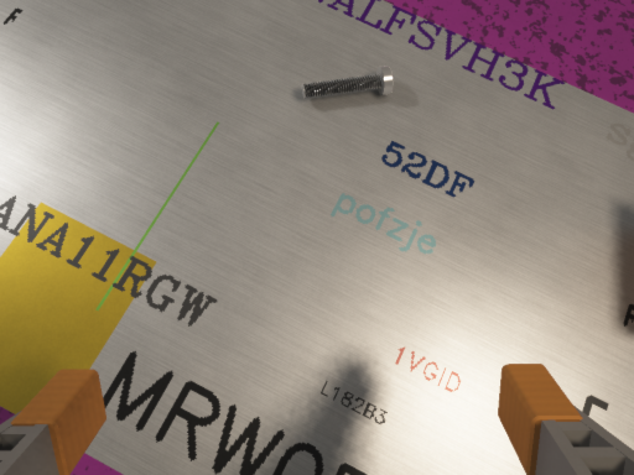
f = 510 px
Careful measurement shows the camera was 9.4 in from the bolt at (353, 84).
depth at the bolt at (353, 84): 9.4 in
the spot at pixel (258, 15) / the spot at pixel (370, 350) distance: 6.9 in
